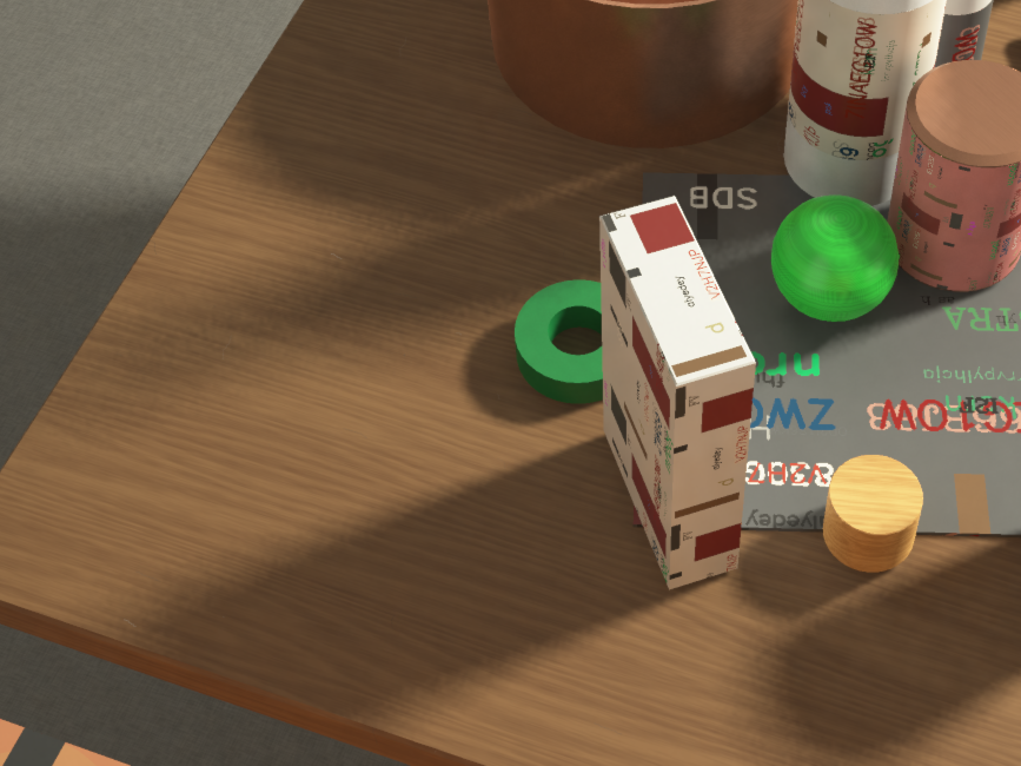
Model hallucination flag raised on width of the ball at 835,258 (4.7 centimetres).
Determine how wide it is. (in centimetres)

I'd say 6.5 centimetres.

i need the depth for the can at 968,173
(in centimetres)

It's roughly 94.5 centimetres from the lens.

